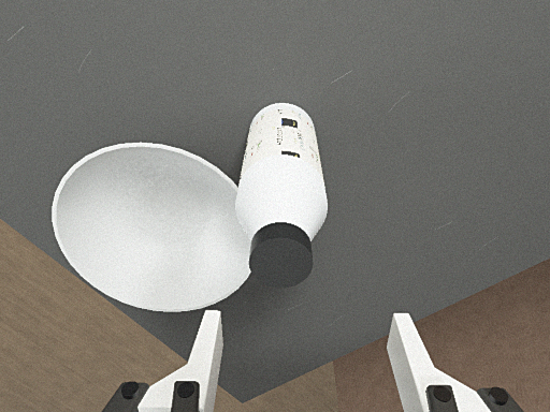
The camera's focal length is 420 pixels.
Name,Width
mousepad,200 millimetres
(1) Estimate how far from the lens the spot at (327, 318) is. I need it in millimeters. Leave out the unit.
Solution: 438
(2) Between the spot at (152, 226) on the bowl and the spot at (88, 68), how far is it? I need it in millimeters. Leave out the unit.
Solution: 141
